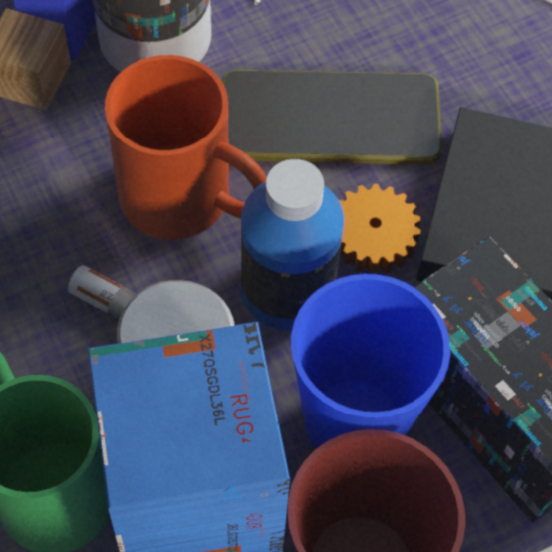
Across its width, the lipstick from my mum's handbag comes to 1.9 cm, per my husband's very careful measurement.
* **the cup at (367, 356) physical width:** 8.4 cm
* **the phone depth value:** 83.8 cm
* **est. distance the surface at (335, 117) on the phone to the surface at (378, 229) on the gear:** 9 cm
